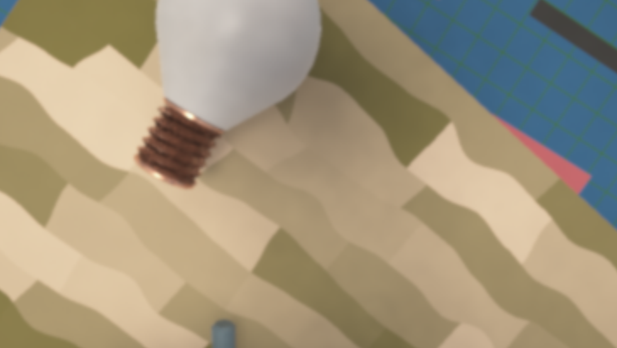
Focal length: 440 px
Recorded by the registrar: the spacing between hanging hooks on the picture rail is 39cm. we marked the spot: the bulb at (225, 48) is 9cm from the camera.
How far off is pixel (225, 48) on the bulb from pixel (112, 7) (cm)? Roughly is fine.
5cm

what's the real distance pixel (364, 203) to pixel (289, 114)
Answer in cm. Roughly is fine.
3cm

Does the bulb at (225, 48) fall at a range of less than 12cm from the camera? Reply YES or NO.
YES

